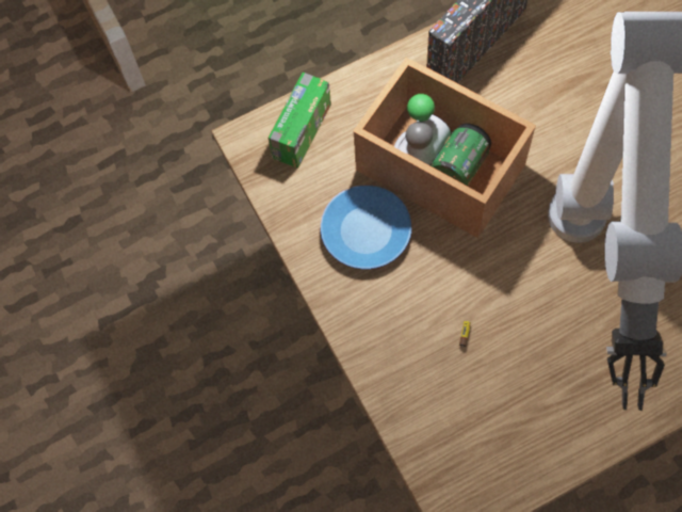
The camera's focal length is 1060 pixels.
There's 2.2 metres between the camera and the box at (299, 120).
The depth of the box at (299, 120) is 2.2 metres.
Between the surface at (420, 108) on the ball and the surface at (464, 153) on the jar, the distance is 0.13 metres.
